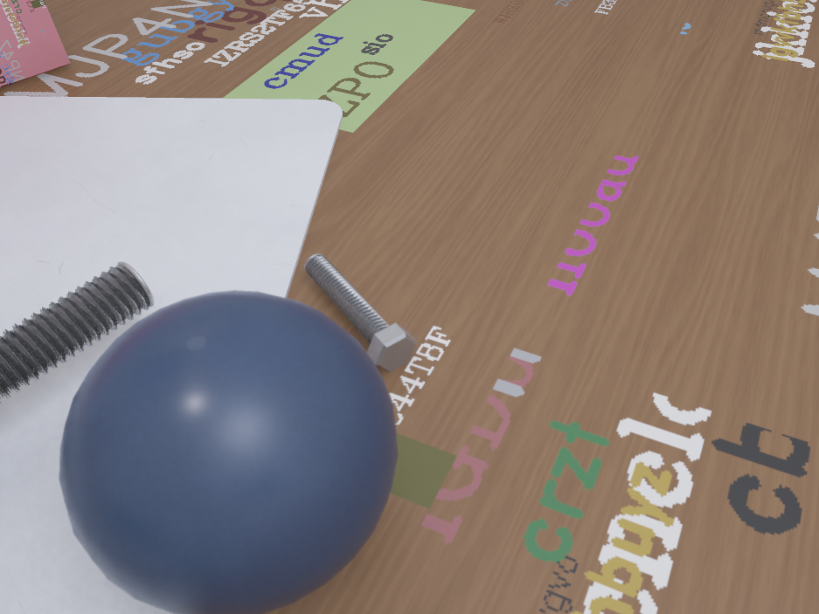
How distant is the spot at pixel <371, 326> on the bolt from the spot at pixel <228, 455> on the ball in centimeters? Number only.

9.5

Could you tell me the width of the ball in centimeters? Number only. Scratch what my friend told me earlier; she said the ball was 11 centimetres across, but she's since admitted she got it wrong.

6.1

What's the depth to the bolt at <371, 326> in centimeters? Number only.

21.7

